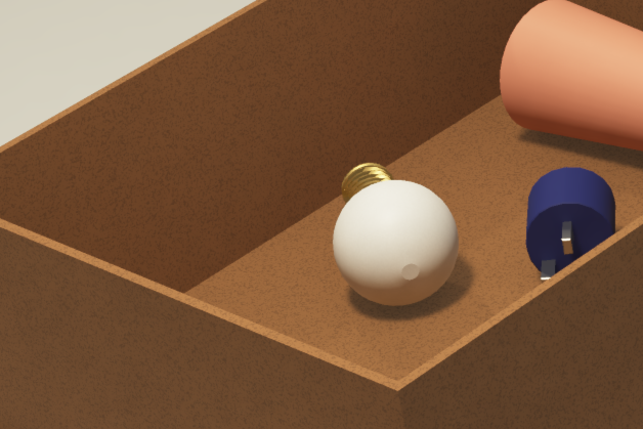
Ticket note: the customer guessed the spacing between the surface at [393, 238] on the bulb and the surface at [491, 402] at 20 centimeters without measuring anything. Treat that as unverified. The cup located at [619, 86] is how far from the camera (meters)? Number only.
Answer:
1.51
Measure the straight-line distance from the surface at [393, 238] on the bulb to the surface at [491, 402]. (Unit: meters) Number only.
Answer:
0.22
